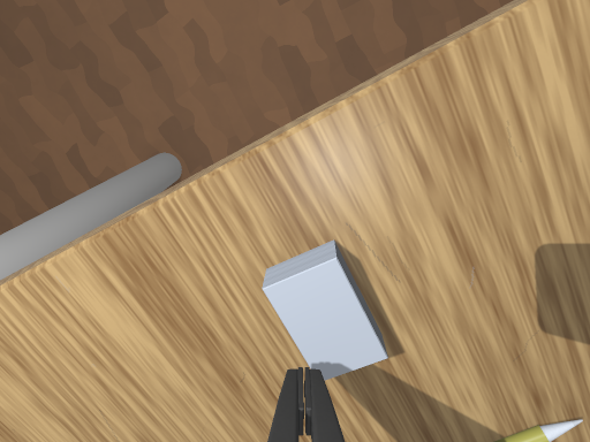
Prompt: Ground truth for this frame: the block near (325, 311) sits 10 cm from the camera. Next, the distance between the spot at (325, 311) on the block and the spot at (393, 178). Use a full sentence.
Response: The segment joining the spot at (325, 311) on the block and the spot at (393, 178) has a length of 4 cm.

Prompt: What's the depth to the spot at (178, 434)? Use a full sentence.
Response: The spot at (178, 434) is at a depth of 13.5 cm.

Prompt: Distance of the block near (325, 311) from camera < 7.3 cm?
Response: no

